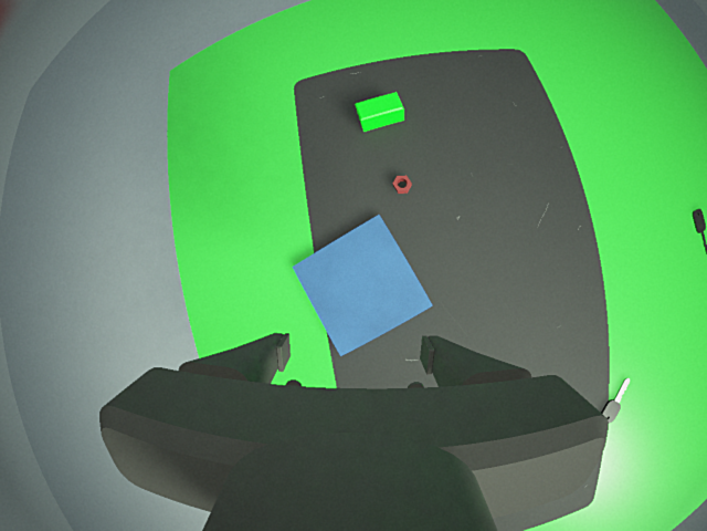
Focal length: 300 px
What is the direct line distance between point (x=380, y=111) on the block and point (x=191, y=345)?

1262mm

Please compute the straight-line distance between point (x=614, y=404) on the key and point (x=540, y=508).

128mm

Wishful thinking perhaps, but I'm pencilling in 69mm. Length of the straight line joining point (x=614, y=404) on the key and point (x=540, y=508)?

128mm

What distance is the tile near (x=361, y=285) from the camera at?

227mm

